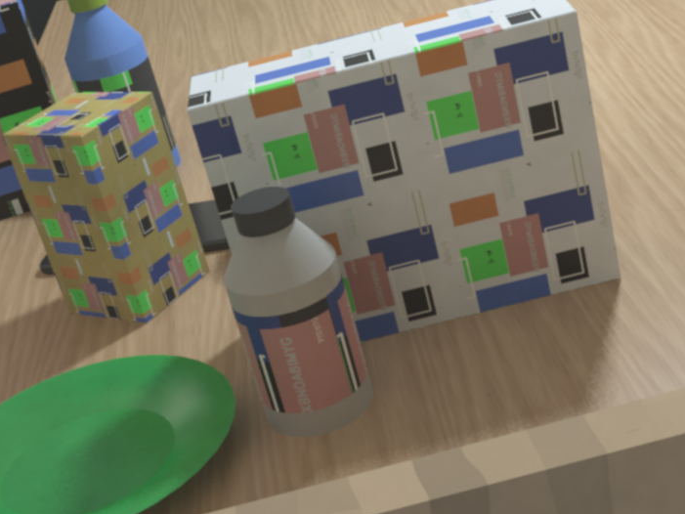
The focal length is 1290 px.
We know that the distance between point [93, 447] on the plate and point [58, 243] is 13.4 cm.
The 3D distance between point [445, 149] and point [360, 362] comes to 9.1 cm.
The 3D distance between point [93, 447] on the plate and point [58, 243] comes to 13.4 cm.
